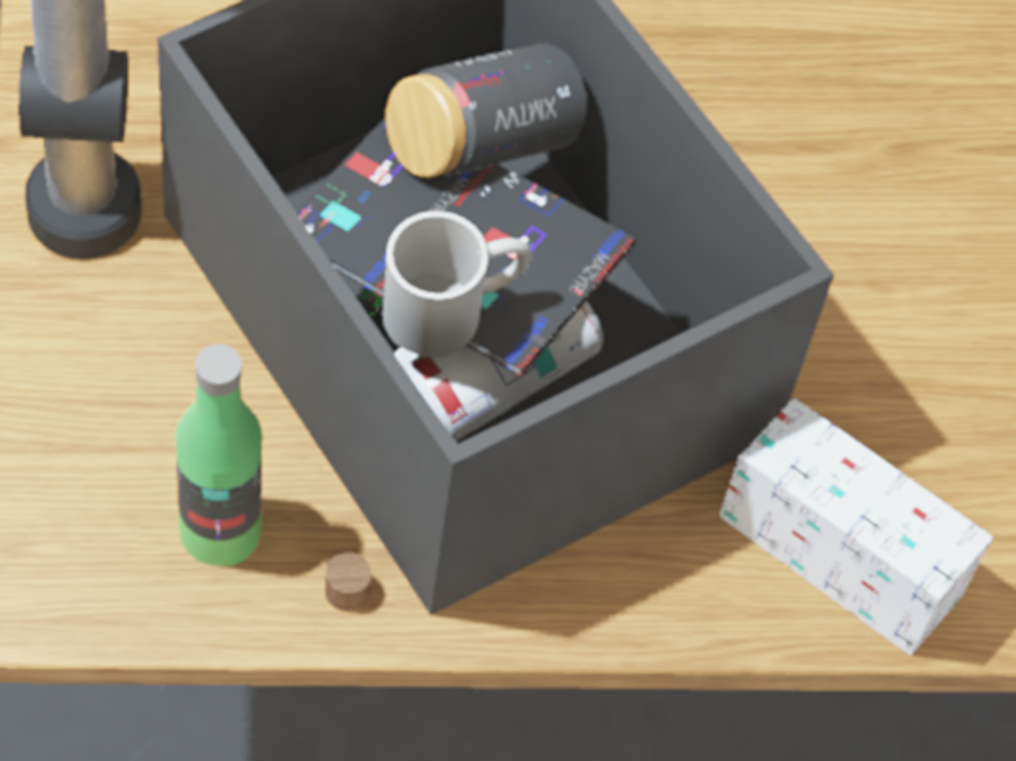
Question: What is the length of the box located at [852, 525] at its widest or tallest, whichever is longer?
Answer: 0.17 m

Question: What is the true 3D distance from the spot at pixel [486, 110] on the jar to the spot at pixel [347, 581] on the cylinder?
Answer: 0.35 m

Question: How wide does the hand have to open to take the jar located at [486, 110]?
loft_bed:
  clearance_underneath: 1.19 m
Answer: 0.08 m

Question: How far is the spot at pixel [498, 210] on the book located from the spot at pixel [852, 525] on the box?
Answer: 0.34 m

